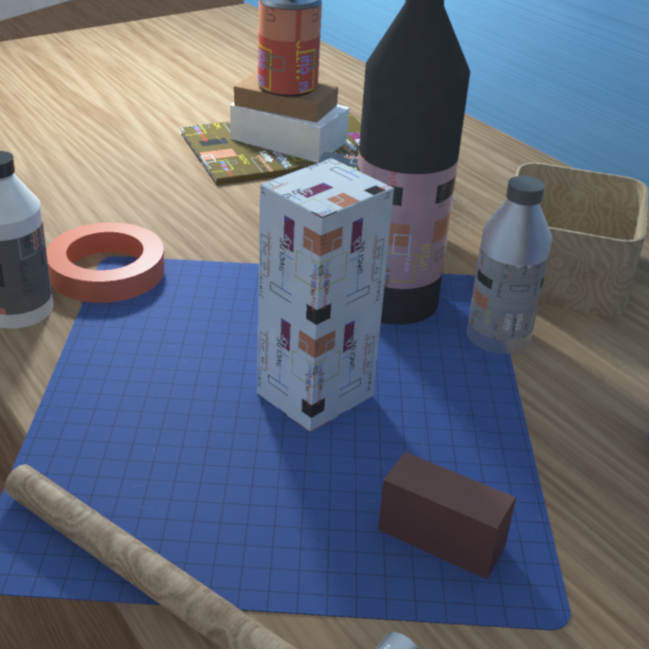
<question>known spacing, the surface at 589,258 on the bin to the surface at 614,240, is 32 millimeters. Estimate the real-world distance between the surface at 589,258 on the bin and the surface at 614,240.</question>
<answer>Straight line: 32 millimeters.</answer>
